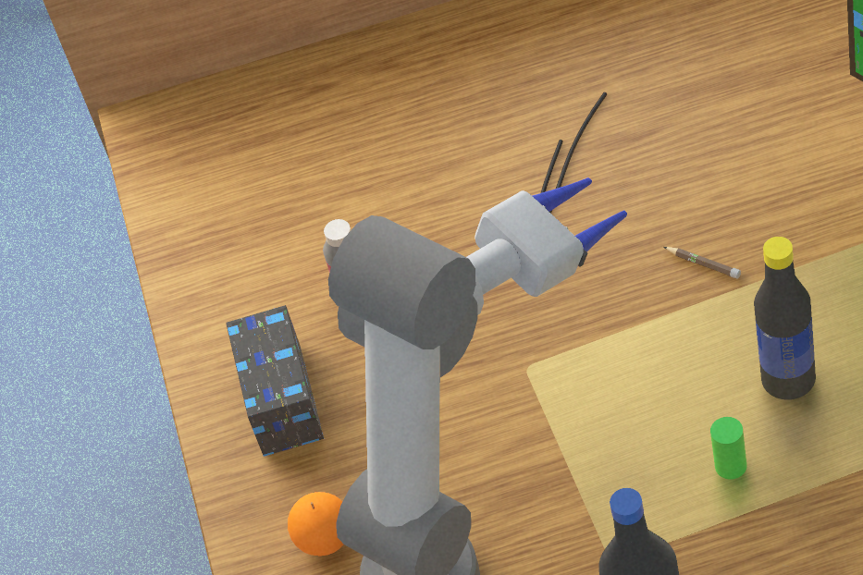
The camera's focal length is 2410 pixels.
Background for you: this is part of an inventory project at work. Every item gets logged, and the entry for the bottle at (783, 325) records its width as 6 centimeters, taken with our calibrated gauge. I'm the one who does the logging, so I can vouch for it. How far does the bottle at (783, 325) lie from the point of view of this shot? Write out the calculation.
Physical span: about 6.0 cm (your figure)
Edges: (756, 320), (811, 316)
Span in pixels = sqrt((811 - 756)^2 + (320 - 316)^2) = 55 px
Distance = focal length * physical span / span in pixels = 2410 * 6.0 / 55 = 262.9 cm
